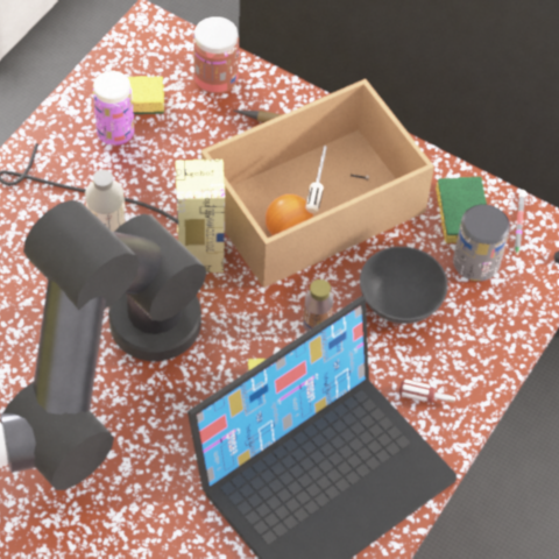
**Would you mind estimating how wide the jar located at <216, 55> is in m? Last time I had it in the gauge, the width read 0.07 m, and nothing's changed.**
0.07

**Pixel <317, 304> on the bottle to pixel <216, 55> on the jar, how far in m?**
0.48

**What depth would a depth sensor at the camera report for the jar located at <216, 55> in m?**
2.55

